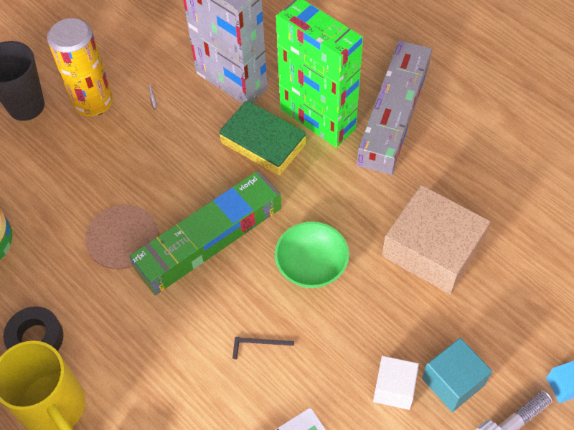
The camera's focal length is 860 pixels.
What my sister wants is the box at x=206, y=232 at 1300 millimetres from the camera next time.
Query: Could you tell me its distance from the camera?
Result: Roughly 983 millimetres.
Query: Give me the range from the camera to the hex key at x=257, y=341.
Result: Roughly 949 millimetres.
